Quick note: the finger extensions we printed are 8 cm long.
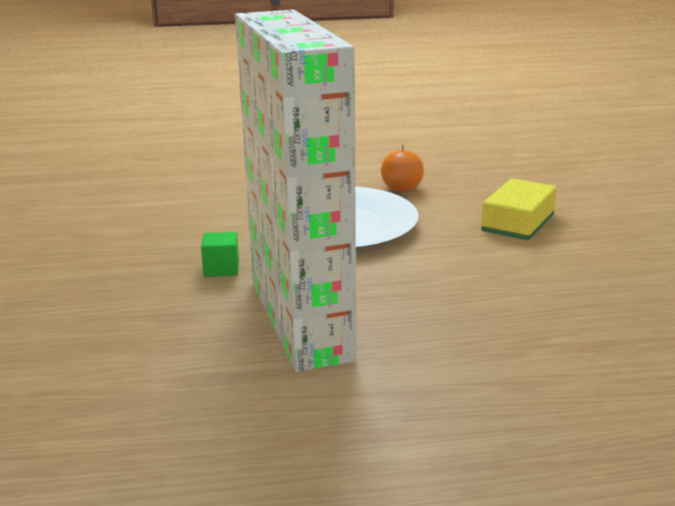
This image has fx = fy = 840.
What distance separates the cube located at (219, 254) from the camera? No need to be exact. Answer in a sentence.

I'd estimate 96 cm.

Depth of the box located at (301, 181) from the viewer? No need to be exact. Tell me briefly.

71 cm from the camera.

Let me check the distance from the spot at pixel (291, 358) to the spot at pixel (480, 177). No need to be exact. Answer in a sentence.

They're about 57 cm apart.

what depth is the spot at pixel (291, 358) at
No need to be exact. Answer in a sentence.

Its depth is about 80 cm.

